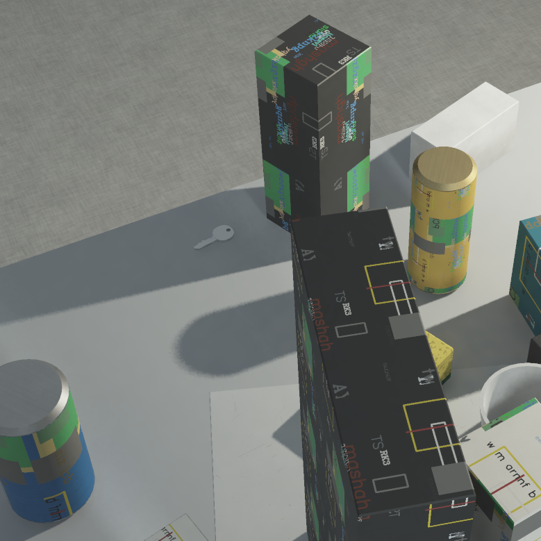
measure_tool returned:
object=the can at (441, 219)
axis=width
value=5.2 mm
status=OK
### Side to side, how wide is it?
5.2 mm can't be right. It looks like about 5.2 centimeters.

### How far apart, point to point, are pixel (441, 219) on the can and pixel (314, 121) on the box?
That's roughly 13.1 centimeters.

